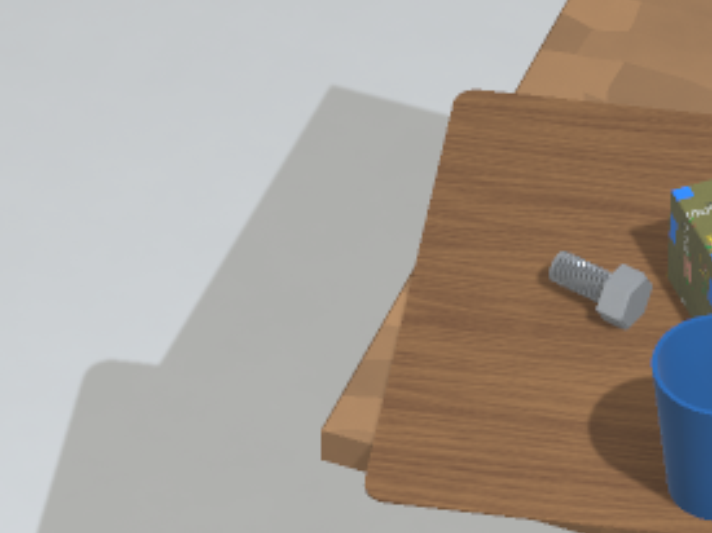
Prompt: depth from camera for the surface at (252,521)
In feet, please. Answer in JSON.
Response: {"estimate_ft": 12.5}

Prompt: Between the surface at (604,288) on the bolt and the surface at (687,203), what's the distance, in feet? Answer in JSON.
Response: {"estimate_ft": 0.2}

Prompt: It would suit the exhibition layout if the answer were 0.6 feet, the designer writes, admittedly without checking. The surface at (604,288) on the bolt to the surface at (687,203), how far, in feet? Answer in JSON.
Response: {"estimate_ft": 0.2}

